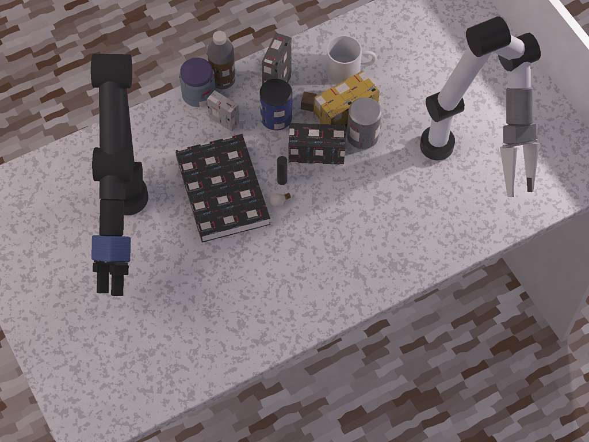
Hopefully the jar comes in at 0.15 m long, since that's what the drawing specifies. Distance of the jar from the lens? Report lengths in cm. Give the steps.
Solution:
True span: about 11.4 cm
Edges: (195, 57), (199, 106)
Span in pixels = sqrt((199 - 195)^2 + (106 - 57)^2) = 49 px
Focal length: about 1290 px
Distance = focal length * true span / span in pixels = 1290 * 11.4 / 49 = 300.1 cm
